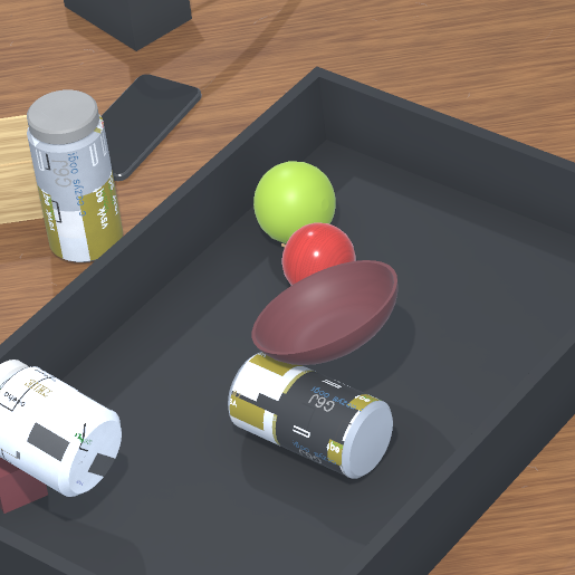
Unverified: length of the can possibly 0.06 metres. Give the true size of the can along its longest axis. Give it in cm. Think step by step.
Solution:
Distance ≈ 228.8 cm
Opposite edges: (233, 380), (387, 448)
Apparent span = √((387 - 233)² + (448 - 380)²) = 168 px
Focal length ≈ 2870 px
Actual span = distance × apparent span / focal length = 228.8 × 168 / 2870 = 13.4 cm
